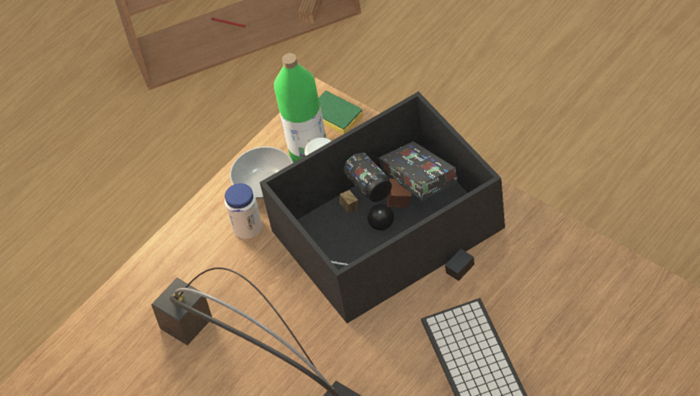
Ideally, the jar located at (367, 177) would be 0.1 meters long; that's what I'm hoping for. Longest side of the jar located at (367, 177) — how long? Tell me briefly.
About 0.11 meters.
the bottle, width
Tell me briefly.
Probably around 0.09 meters.
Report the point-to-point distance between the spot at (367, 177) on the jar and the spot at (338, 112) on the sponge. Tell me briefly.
Somewhere around 0.31 meters.
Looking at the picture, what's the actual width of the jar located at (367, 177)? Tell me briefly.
It measures about 0.06 meters.
